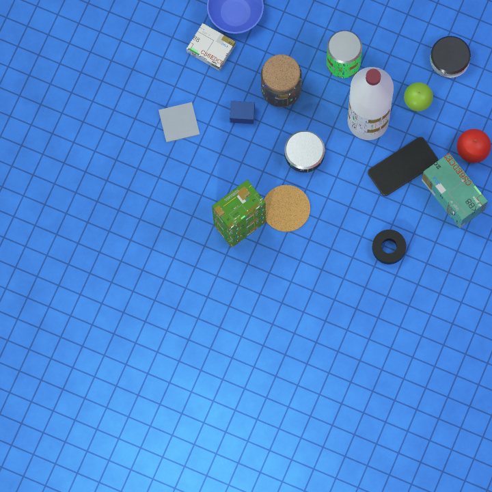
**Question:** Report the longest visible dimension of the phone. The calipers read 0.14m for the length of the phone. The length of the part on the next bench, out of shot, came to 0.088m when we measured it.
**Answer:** 0.14m

